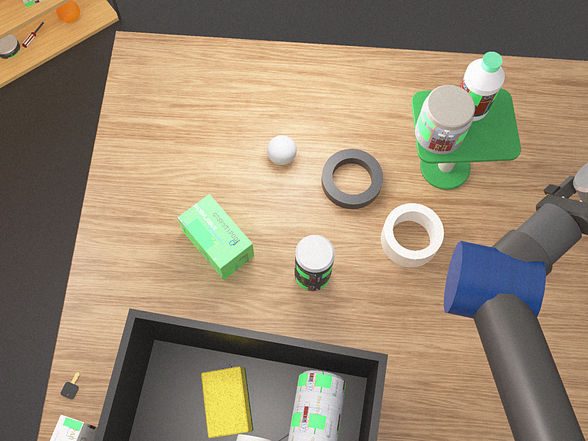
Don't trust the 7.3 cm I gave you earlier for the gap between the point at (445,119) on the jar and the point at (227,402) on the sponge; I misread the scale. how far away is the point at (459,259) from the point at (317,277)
32.4 cm.
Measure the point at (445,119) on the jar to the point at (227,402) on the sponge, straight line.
57.1 cm.
